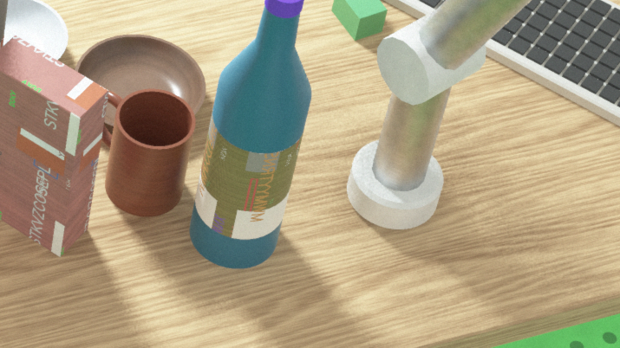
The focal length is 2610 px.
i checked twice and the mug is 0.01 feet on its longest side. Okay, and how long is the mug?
That 0.01 feet doesn't fit this picture. I'd estimate 0.4 feet.
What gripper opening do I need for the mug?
roughly 0.2 feet
